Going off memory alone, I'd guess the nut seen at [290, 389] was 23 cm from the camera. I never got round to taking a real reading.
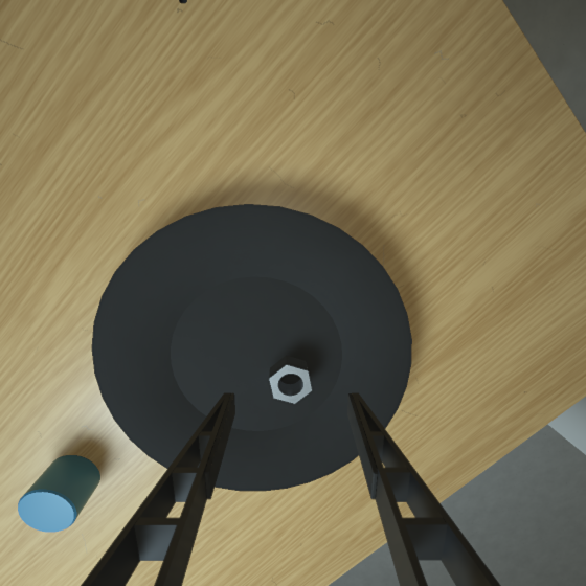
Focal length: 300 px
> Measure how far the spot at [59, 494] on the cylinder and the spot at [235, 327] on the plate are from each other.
16 cm
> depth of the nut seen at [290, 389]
21 cm
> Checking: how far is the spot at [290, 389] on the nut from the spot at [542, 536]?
207 cm
